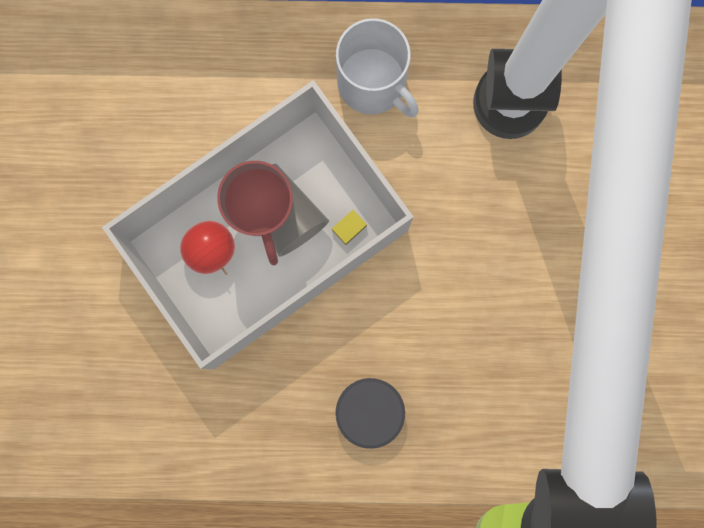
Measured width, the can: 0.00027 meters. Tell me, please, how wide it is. It looks closer to 0.08 meters, so I'd double-check that 0.00027 meters.
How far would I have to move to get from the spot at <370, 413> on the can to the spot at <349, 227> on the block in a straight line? 0.23 meters.
